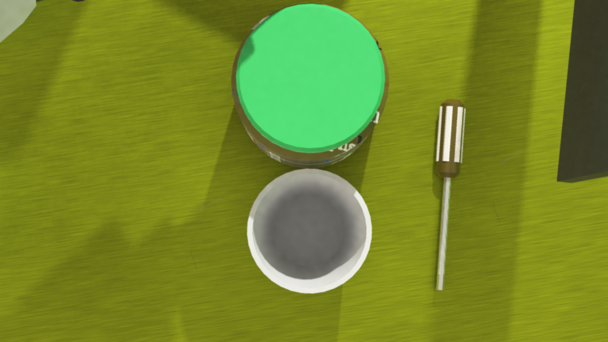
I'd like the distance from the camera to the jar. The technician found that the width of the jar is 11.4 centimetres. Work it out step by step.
Actual span = 11.4 cm (as stated)
Edge pixels: (245, 37), (372, 130)
Apparent span = √((372 - 245)² + (130 - 37)²) = 157 px
Focal length ≈ 1320 px
Distance from the camera = focal length × actual span / apparent span = 1320 × 11.4 / 157 = 95.8 cm
